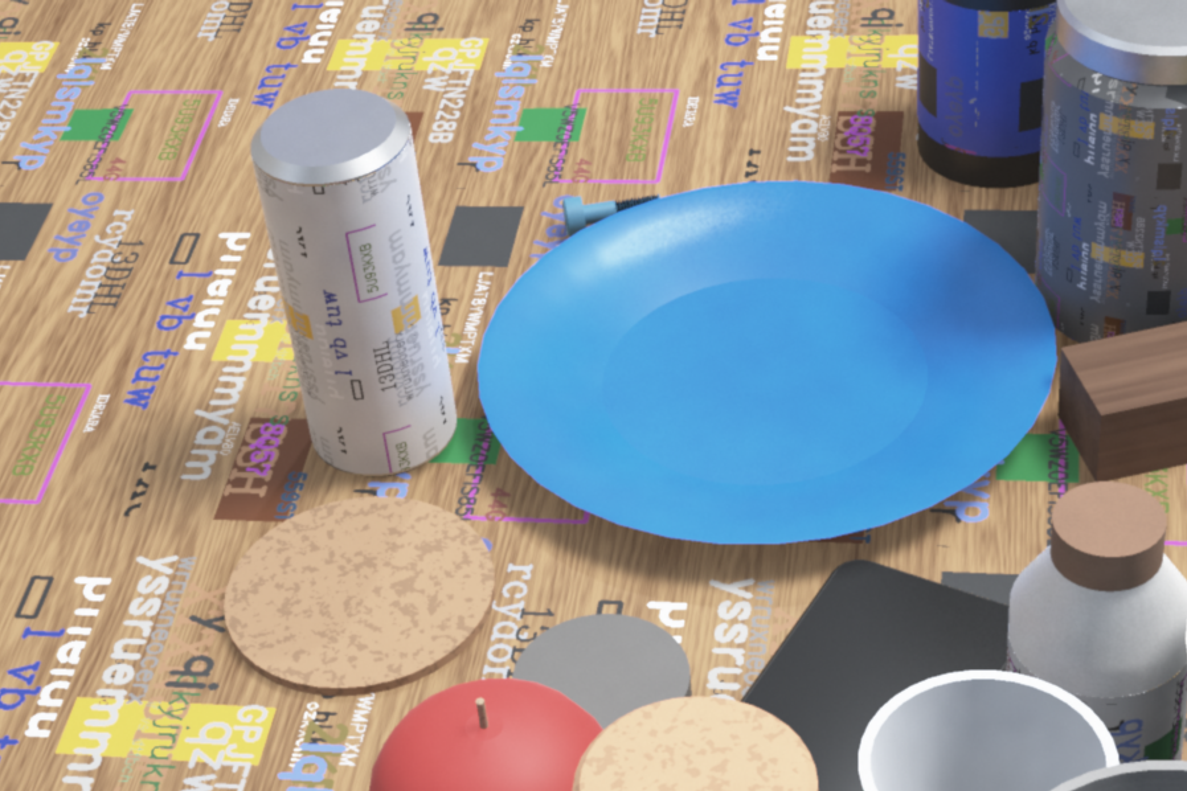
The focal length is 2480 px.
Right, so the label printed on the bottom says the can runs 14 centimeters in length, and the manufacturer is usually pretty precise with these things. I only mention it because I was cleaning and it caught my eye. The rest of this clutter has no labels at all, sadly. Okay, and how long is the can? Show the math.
Real size: about 14.0 cm (given)
So the length is 14.0 cm.
